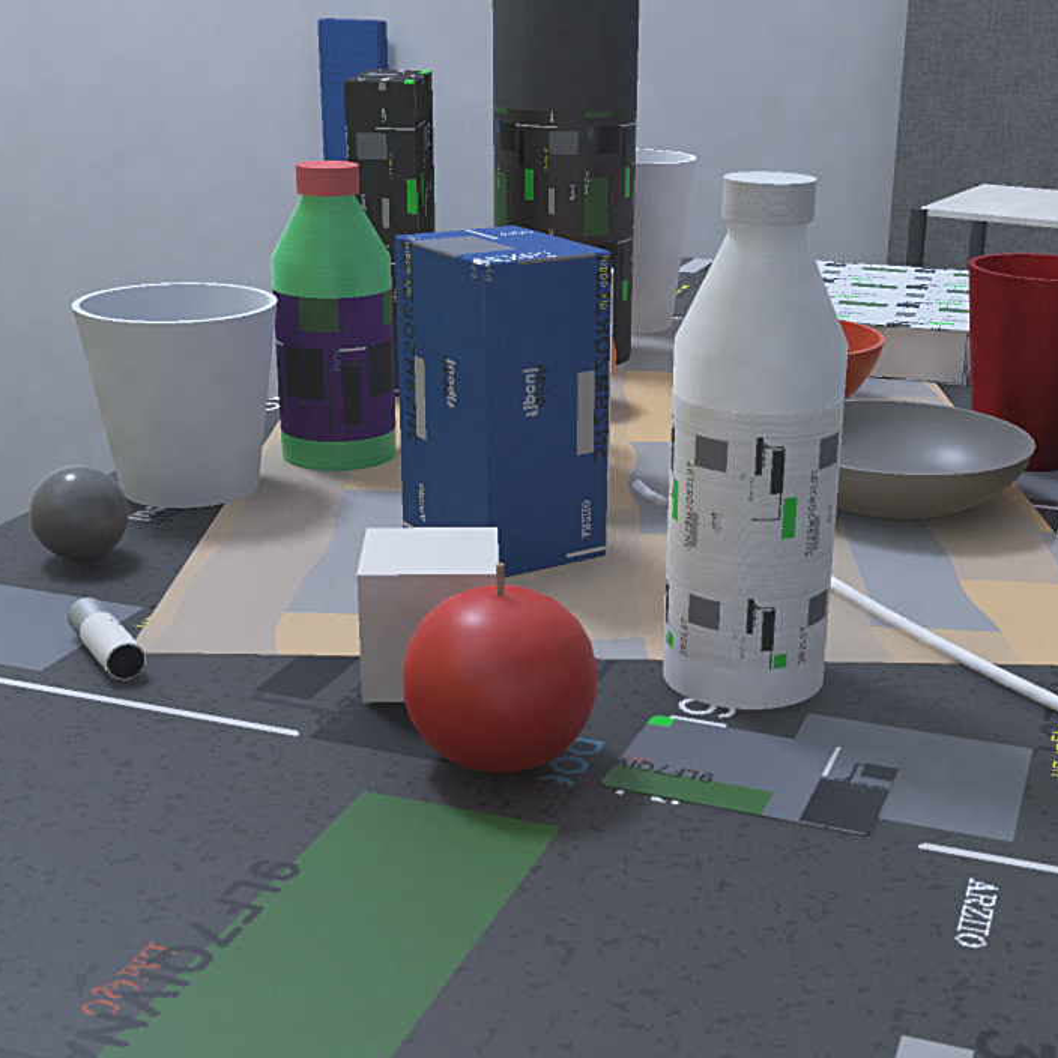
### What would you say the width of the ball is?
1.5 inches.

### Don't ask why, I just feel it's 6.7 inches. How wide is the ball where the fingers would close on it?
1.5 inches.

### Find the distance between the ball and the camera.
26.2 inches.

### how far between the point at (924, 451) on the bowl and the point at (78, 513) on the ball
16.1 inches.

